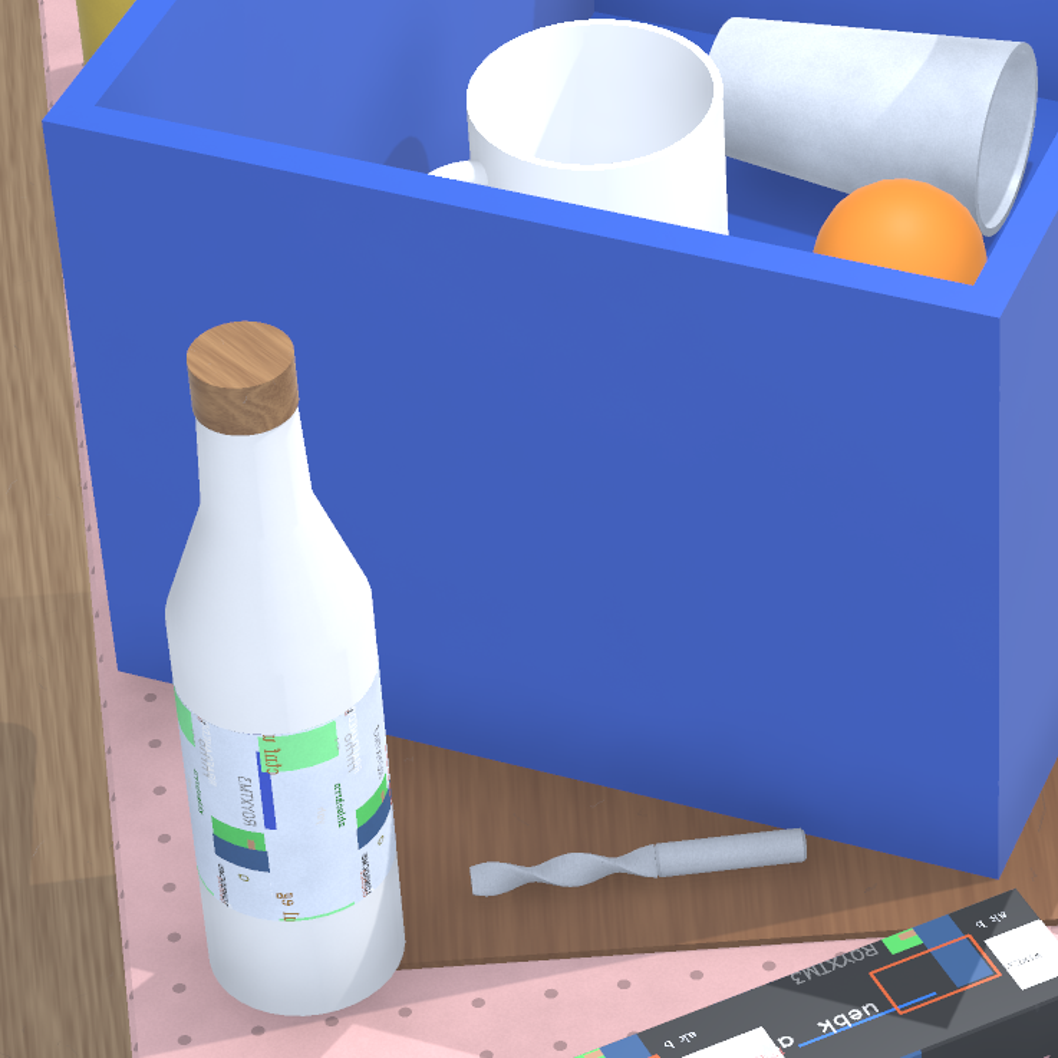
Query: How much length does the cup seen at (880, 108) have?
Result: Probably 0.11 m.
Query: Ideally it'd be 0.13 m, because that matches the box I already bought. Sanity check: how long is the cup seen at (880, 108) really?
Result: It comes to about 0.11 m.
